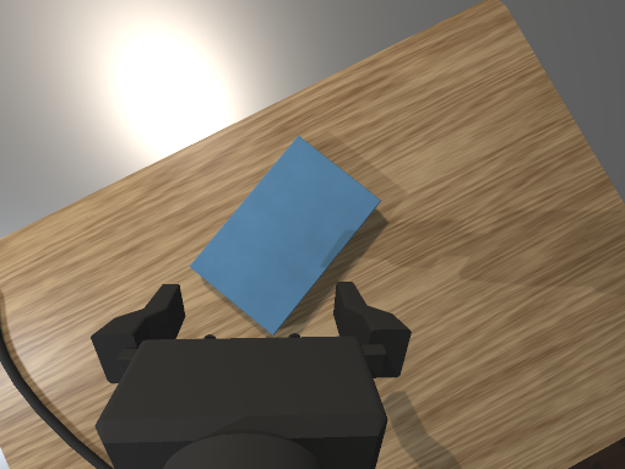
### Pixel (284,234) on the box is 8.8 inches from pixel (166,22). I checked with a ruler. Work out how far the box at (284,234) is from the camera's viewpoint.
9.1 inches

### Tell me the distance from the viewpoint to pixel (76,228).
9.2 inches

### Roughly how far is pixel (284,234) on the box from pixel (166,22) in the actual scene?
8.8 inches

